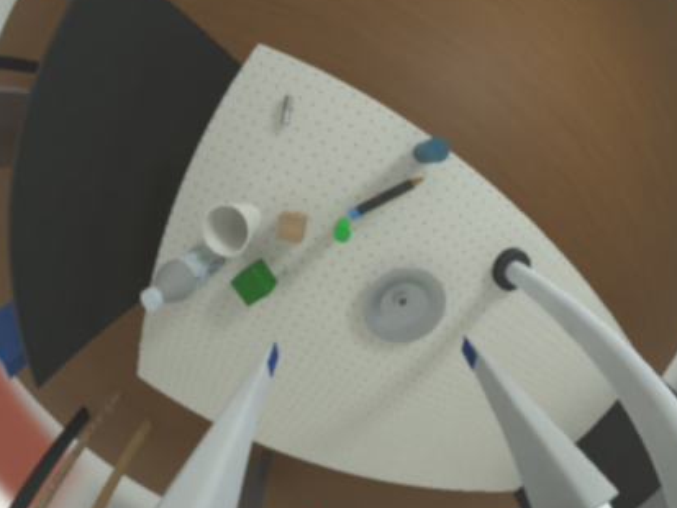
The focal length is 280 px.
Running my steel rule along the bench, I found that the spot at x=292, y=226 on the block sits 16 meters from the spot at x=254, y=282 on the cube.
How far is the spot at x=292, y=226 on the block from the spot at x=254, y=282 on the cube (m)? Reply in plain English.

That 16 meters doesn't fit this picture. I'd estimate 0.115 meters.

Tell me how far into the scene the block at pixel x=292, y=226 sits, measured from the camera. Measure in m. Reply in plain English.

The depth is 0.44 meters.

